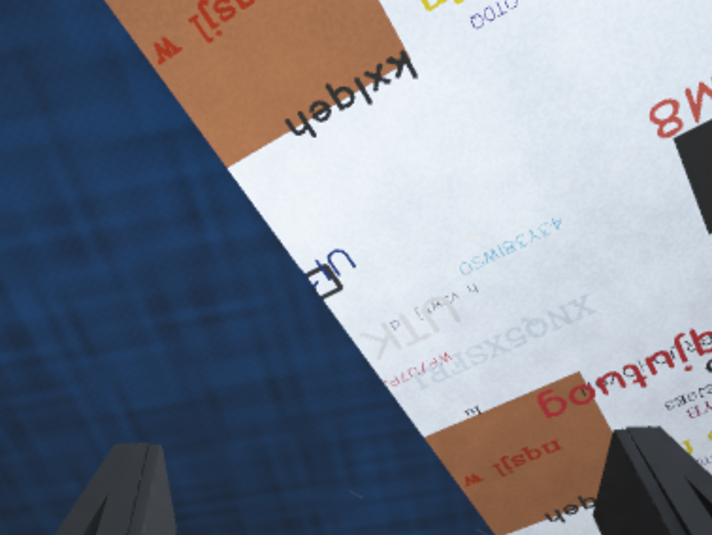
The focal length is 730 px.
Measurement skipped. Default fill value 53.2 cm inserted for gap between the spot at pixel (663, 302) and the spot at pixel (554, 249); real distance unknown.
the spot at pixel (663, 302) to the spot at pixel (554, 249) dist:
2.8 cm
